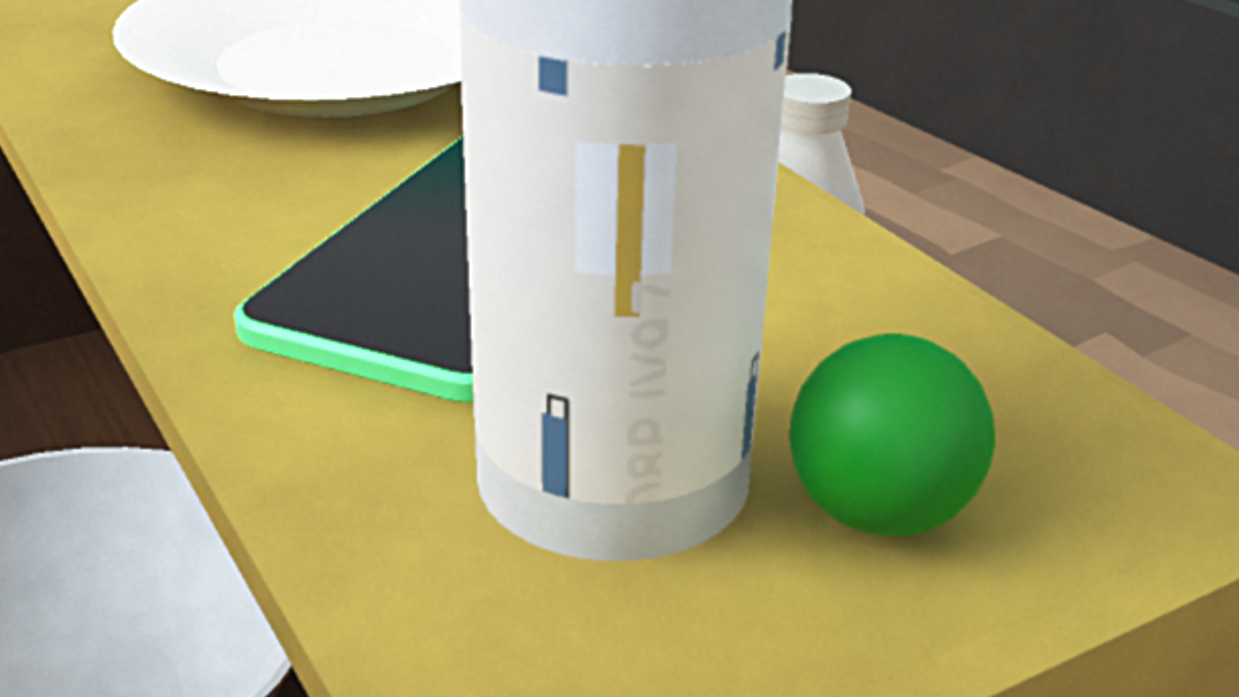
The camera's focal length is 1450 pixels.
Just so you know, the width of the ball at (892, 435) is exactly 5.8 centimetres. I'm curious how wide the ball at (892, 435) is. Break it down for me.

Actual size = 5.8 cm, as given
There's nothing to calculate: the width is 5.8 cm.
